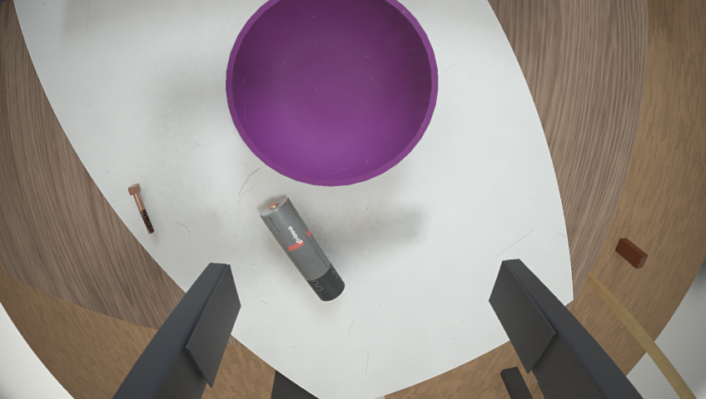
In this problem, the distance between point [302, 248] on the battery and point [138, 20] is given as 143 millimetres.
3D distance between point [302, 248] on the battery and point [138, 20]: 143 millimetres
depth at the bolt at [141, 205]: 132 millimetres
